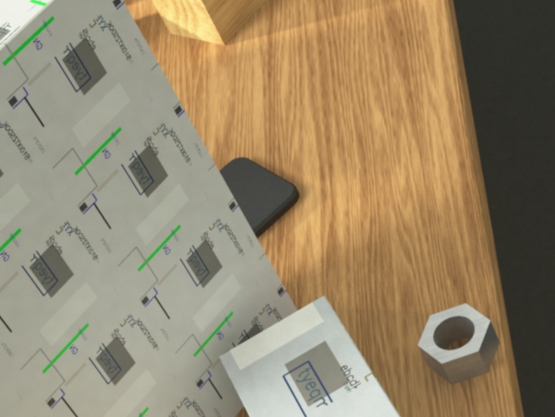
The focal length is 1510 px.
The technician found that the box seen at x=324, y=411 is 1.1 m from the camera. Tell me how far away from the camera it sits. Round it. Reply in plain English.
You said it's 1.1 m.
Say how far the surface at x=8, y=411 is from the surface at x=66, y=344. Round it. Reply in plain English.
I get 0.06 m.
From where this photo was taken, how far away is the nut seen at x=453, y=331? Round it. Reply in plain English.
1.2 m from the camera.
